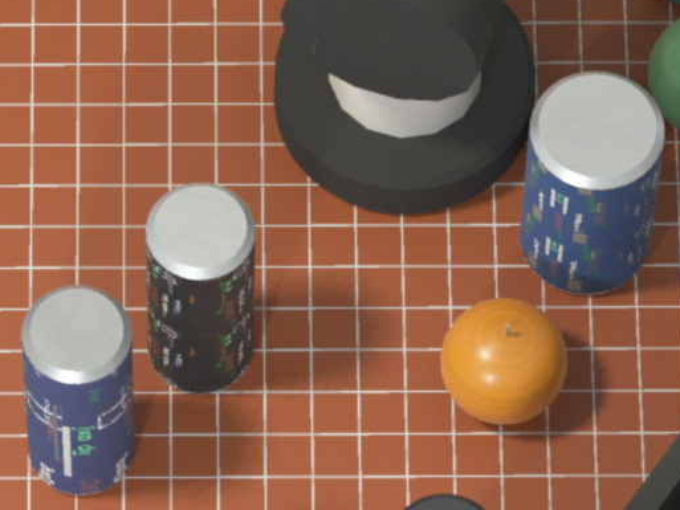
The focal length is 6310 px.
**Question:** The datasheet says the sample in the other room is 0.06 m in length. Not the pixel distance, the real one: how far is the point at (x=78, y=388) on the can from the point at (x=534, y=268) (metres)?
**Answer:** Roughly 0.28 m in a straight line.

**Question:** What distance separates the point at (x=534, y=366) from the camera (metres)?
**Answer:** Its depth is about 3.12 m.

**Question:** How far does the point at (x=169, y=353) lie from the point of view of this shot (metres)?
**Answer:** It's roughly 3.13 m from the lens.

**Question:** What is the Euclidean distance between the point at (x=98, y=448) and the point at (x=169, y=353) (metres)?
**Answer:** I get 0.07 m.

